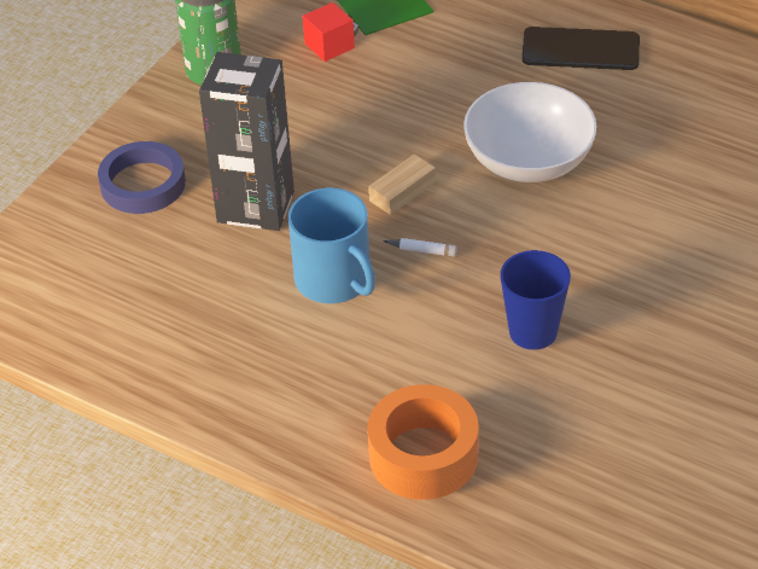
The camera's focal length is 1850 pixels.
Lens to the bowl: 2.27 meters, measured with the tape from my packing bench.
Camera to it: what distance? The depth is 2.27 meters.
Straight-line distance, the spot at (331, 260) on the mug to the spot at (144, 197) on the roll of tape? I get 0.28 meters.
